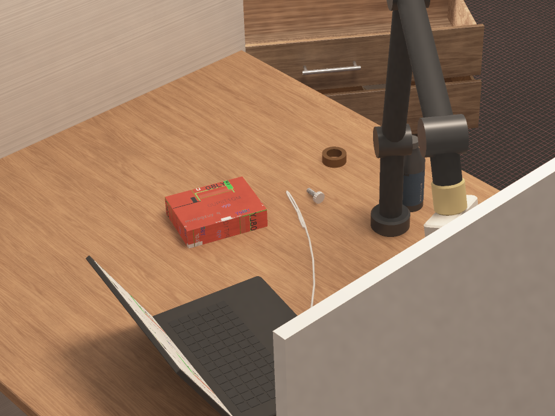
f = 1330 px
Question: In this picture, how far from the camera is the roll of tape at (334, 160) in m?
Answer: 2.72m

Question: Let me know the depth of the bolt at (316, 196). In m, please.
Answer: 2.61m

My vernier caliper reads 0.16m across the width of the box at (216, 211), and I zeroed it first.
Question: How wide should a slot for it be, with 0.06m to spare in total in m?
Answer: 0.22m

